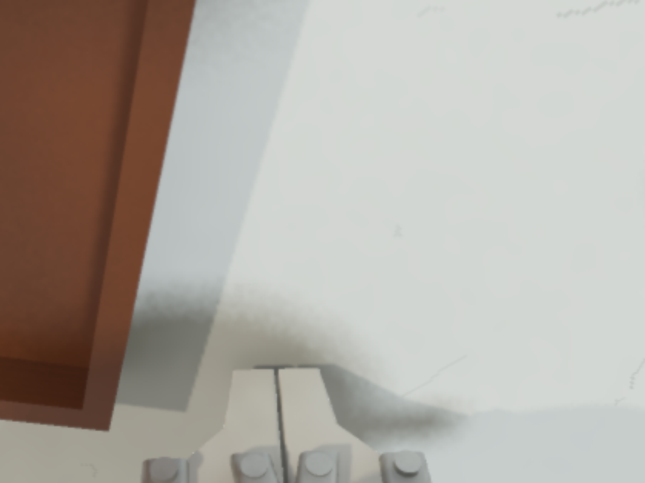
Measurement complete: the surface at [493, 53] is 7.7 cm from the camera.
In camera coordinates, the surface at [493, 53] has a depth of 7.7 cm.
